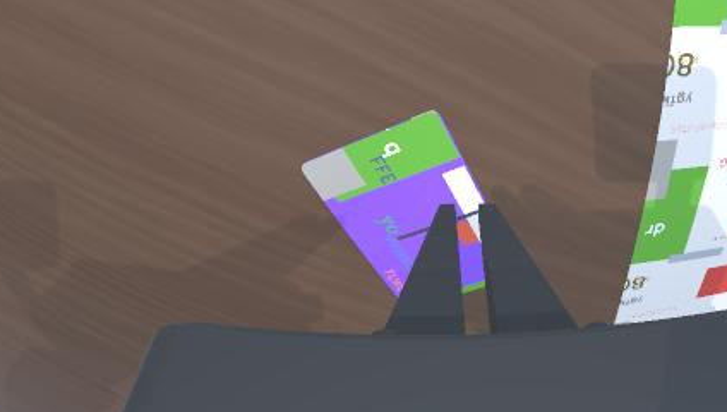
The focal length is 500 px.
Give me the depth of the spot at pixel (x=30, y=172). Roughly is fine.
Approximately 0.2 m.
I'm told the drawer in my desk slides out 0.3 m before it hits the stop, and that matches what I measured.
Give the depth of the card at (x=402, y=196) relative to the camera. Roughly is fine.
Somewhere near 0.18 m.
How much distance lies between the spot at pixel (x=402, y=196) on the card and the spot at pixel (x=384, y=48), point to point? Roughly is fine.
About 0.06 m.
